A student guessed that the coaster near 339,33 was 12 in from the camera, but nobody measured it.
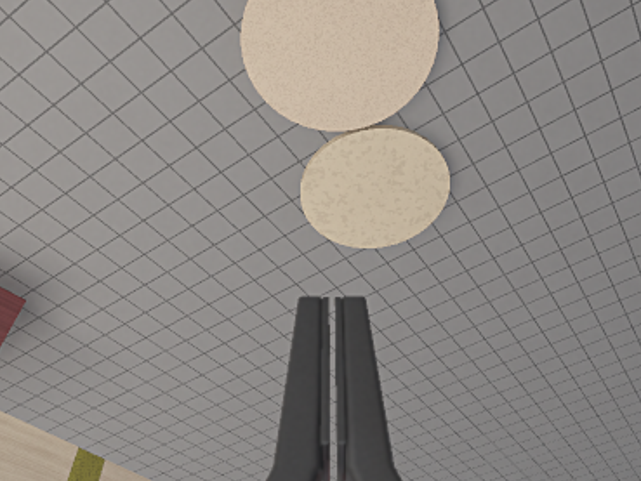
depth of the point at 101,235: 12 in
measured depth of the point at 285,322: 14 in
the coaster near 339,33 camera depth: 8 in
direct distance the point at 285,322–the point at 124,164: 6 in
